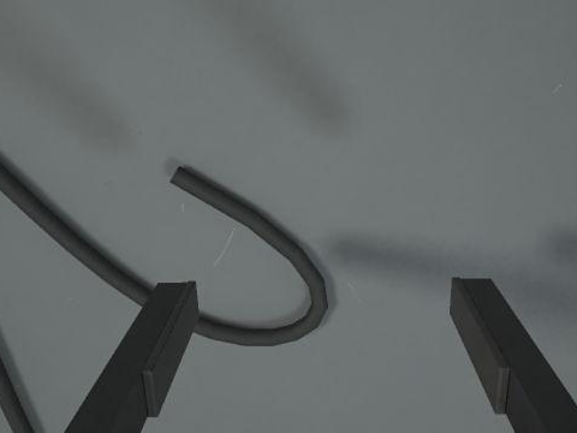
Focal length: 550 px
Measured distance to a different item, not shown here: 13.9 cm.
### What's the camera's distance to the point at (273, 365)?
21.5 cm

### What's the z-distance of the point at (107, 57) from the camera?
17.4 cm

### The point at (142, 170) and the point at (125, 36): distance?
4.2 cm

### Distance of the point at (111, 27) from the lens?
17.1 cm

